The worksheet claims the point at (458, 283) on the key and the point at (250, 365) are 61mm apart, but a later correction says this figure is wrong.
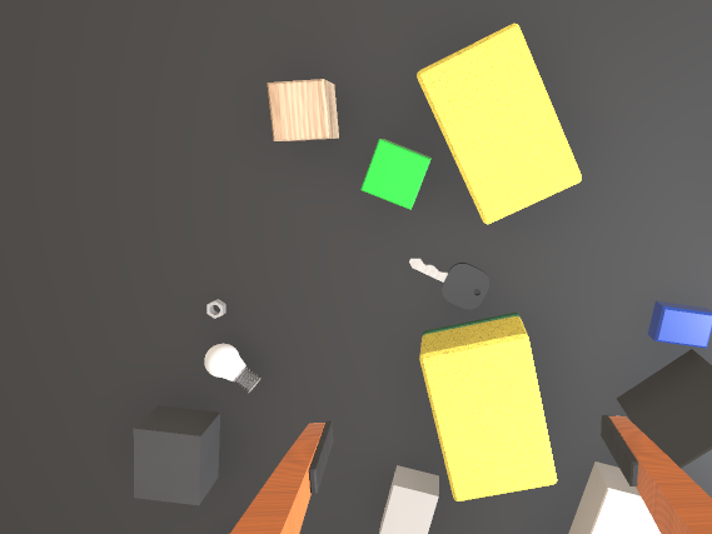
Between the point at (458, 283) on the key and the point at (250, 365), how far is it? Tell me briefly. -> Around 140mm.
